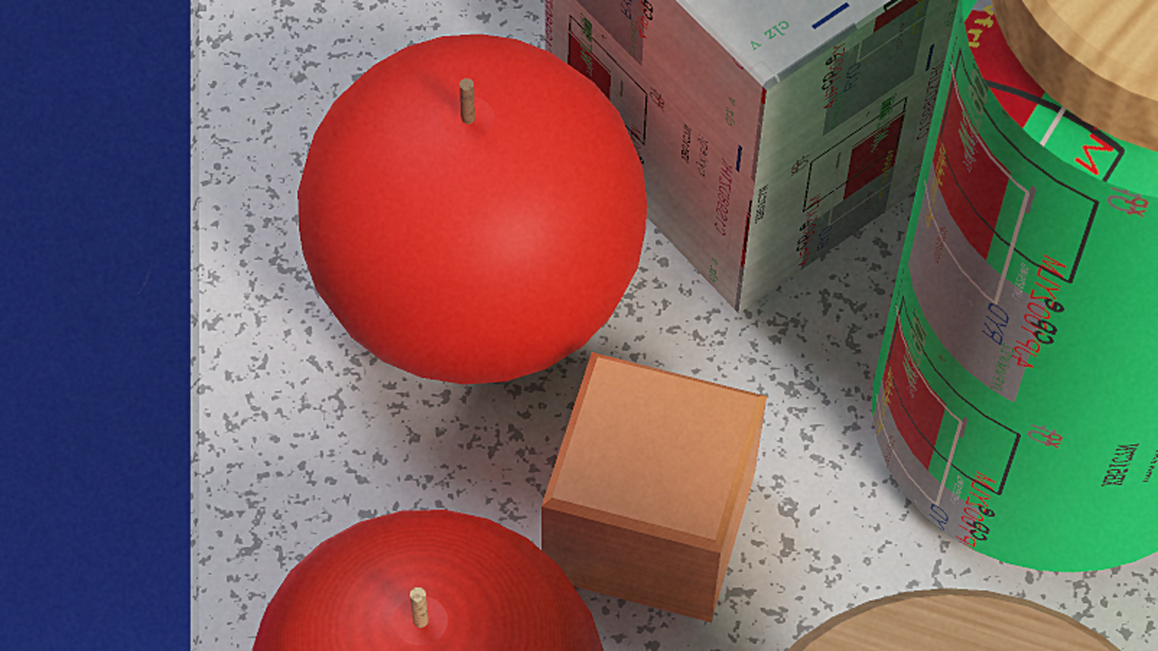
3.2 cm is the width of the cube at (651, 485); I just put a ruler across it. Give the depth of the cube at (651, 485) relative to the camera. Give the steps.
True span = 3.2 cm (your figure)
Opposite edges: (556, 461), (742, 510)
Apparent span = √((742 - 556)² + (510 - 461)²) = 192 px
Focal length ≈ 2710 px
Distance from the camera = focal length · true span / apparent span = 2710 · 3.2 / 192 = 45.2 cm
